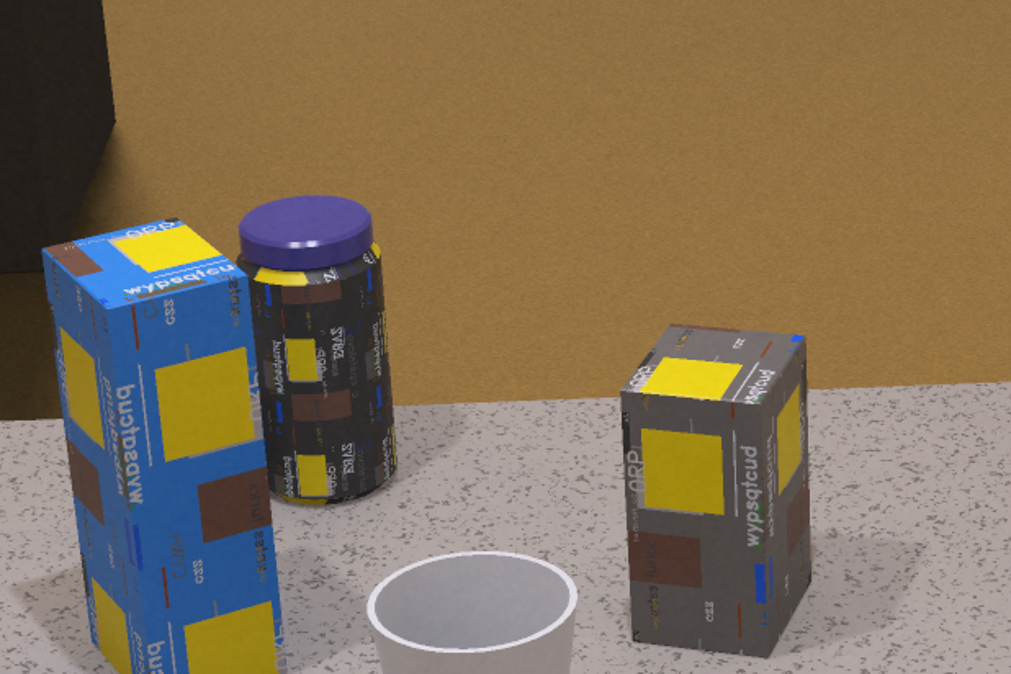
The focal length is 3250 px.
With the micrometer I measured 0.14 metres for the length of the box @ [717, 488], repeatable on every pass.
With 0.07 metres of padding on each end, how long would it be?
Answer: 0.28 metres.
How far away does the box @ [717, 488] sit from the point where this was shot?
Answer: ~1.37 metres.
